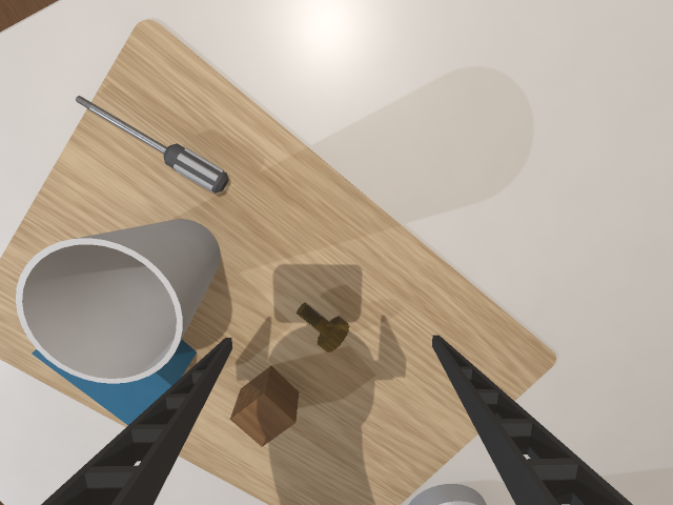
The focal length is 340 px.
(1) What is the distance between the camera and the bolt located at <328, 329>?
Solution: 27.3 cm from the camera.
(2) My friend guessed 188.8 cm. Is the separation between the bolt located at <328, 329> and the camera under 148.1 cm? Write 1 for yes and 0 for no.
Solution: 1
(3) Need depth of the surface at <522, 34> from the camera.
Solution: The camera is 23.7 cm from the surface at <522, 34>.
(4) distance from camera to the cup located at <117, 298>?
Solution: Close to 22.4 cm.
